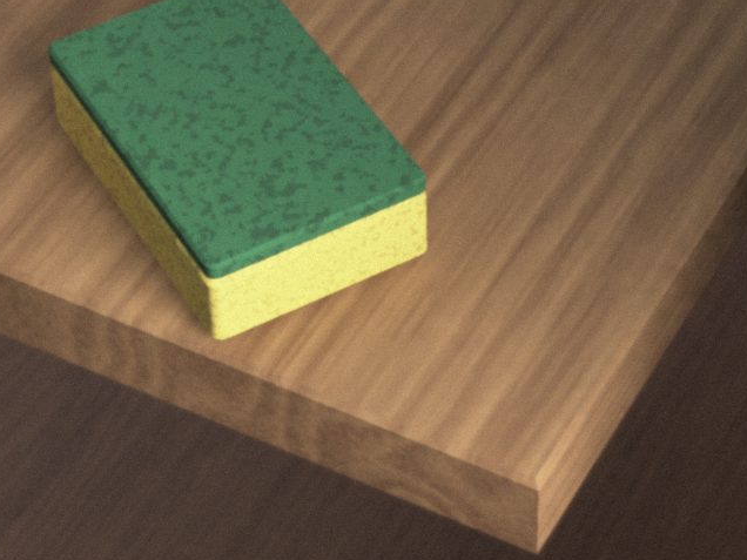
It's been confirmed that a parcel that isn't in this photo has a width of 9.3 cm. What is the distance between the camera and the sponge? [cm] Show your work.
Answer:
Physical size ≈ 7.0 cm
Endpoints: (132, 223), (341, 73)
Size in pixels = √((341 - 132)² + (223 - 73)²) = 257 px
Focal length ≈ 2890 px
Distance from the camera = focal length · physical size / size in pixels = 2890 · 7.0 / 257 = 78.7 cm
